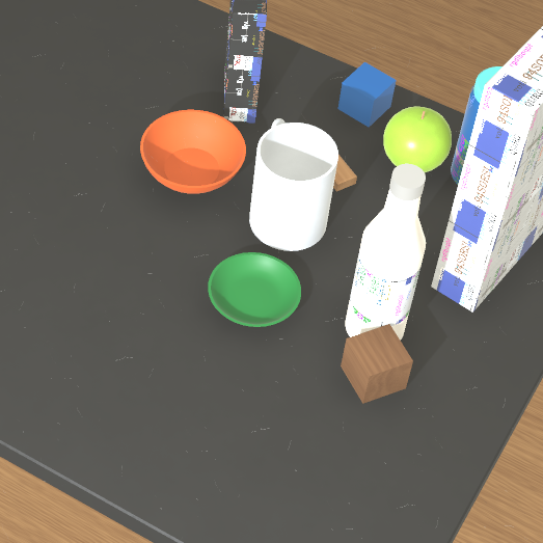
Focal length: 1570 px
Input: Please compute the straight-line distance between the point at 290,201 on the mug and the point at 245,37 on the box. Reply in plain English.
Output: The distance is about 0.6ft.
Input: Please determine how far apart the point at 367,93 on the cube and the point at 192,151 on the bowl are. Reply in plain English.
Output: Roughly 0.7ft.
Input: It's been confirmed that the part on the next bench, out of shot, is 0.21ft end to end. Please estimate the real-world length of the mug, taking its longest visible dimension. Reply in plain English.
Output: Roughly 0.4ft.
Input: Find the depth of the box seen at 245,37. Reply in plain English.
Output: Looks like 5.5ft.
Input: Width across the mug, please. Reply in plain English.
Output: It measures about 0.3ft.
